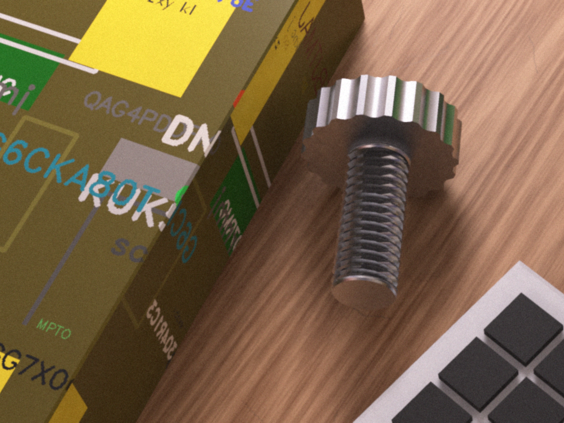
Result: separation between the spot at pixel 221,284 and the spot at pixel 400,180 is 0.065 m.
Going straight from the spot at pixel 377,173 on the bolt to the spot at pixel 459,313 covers 0.048 m.
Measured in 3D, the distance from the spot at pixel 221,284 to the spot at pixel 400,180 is 0.065 m.
